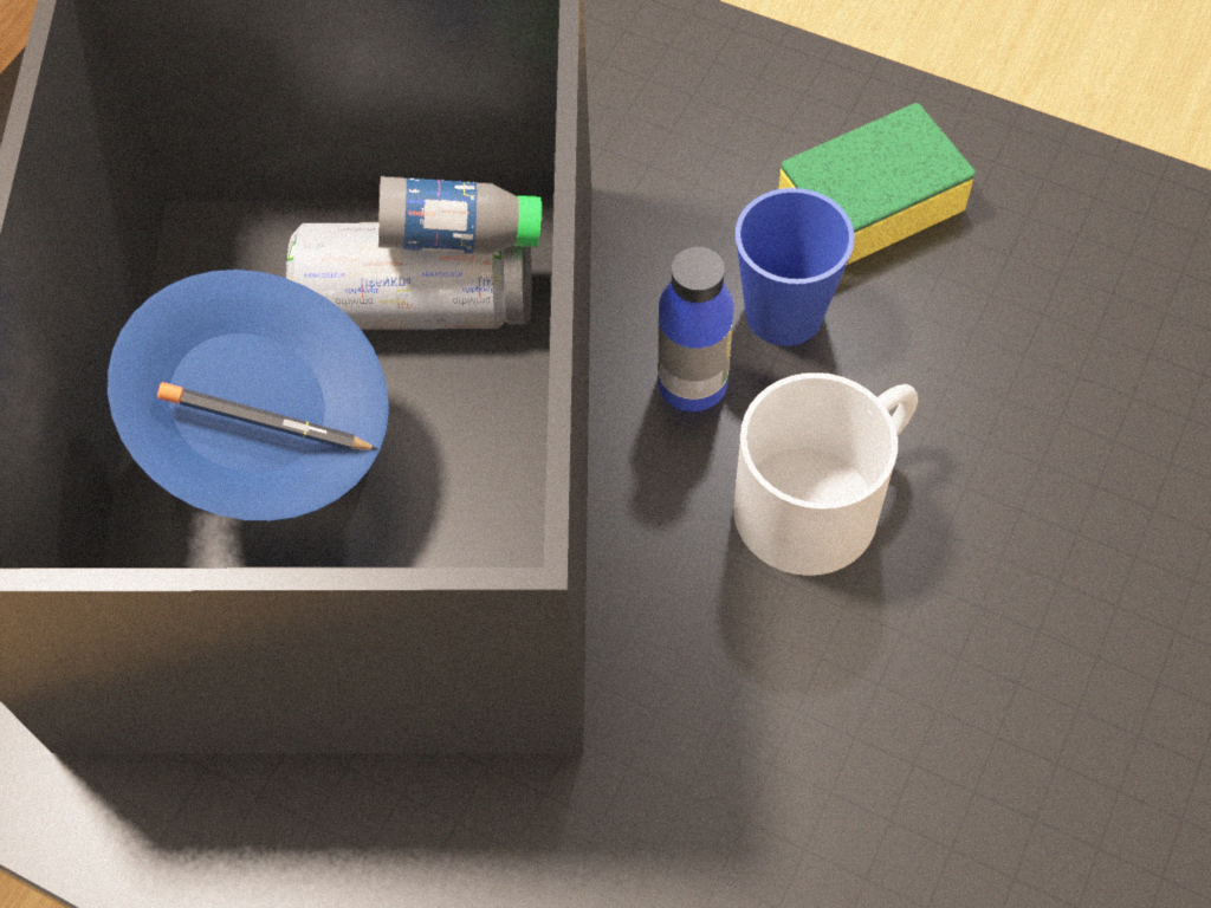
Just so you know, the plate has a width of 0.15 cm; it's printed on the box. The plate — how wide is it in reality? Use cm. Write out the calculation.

0.15 cm can't be right, so I'll go by the picture.
Distance ~ 89.4 cm
Edge pixels: (108, 394), (387, 394)
Size in pixels = 387 - 108 = 279 px
Focal length ~ 1600 px
Actual size = distance * size in pixels / focal length = 89.4 * 279 / 1600 = 15.6 cm
